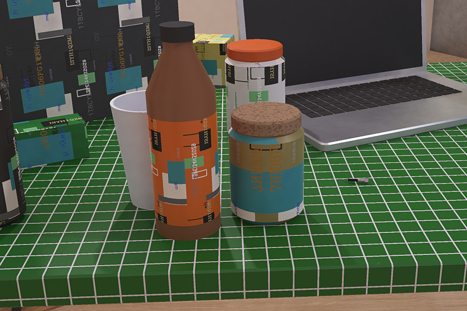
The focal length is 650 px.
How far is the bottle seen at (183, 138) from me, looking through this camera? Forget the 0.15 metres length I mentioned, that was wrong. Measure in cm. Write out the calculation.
Real size ≈ 19.7 cm
Edge pixels: (176, 21), (189, 240)
Size in pixels = √((189 - 176)² + (240 - 21)²) = 219 px
Depth = focal length × real size / size in pixels = 650 × 19.7 / 219 = 58.5 cm
